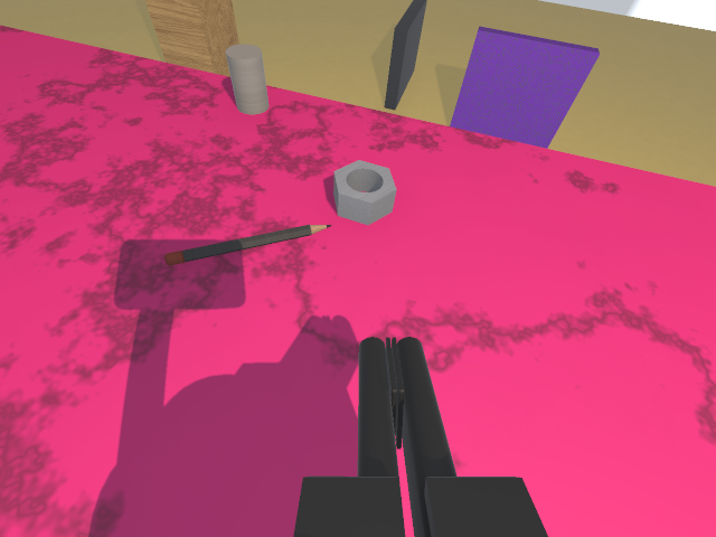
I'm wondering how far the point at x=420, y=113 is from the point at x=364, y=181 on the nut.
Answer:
Around 205.5 centimeters.
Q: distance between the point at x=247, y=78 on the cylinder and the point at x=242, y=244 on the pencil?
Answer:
That's roughly 15.8 centimeters.
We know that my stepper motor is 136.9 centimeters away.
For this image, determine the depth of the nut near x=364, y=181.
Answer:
Approximately 25.5 centimeters.
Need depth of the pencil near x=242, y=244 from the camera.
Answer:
21.7 centimeters.
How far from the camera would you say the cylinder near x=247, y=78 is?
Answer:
Depth: 29 centimeters.
